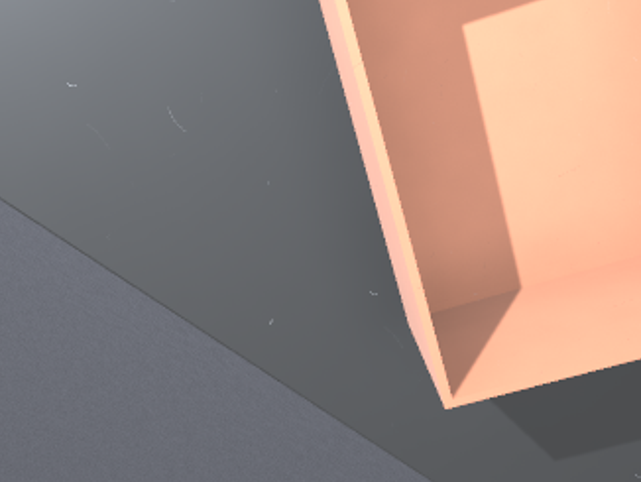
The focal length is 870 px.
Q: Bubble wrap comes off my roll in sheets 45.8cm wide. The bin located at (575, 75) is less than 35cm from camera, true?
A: no
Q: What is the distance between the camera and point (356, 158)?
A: 42.1cm
